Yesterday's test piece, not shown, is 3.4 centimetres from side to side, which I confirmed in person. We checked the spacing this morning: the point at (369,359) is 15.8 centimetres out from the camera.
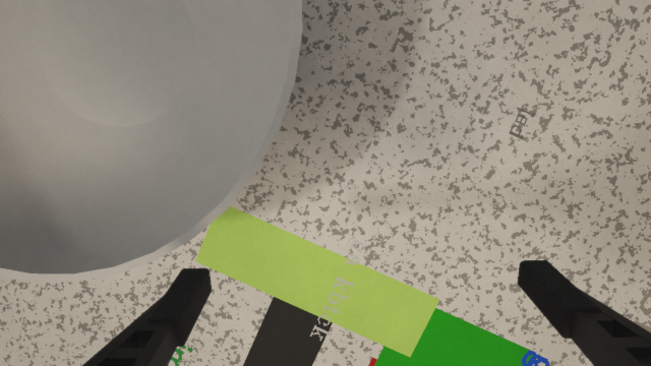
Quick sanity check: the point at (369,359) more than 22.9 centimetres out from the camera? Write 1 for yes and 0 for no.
0
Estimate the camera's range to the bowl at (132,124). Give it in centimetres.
Approximately 14.9 centimetres
